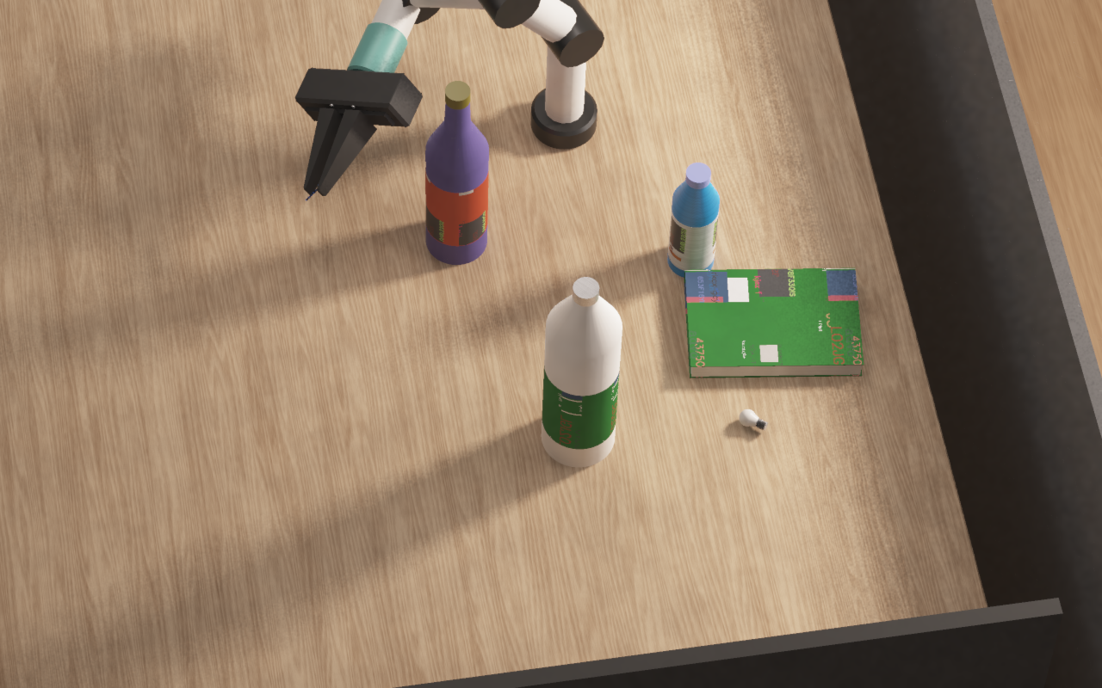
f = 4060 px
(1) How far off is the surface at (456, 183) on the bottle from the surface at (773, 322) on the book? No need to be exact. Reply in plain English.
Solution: approx 42 cm
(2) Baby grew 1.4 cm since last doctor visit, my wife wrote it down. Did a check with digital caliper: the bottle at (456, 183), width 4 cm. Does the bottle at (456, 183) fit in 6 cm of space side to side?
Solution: yes
